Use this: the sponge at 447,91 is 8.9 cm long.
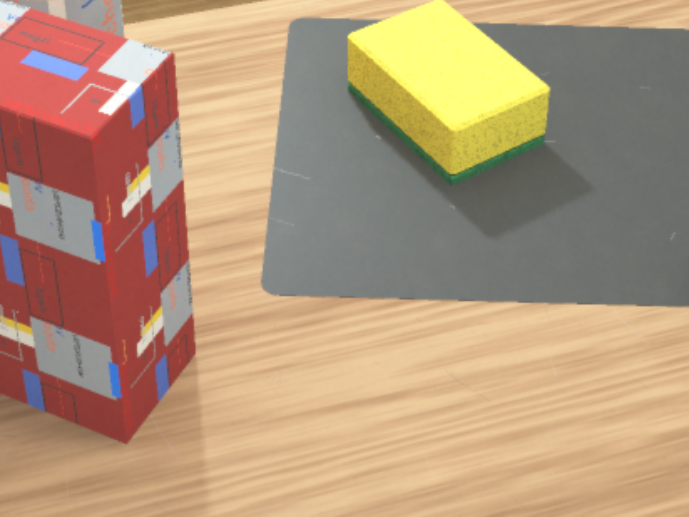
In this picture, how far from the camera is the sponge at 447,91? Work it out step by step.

Physical span: about 8.9 cm (given)
Edge pixels: (378, 23), (519, 154)
Apparent span = sqrt((519 - 378)^2 + (154 - 23)^2) = 192 px
Focal length: about 1650 px
Depth = focal length * physical span / apparent span = 1650 * 8.9 / 192 = 76.5 cm
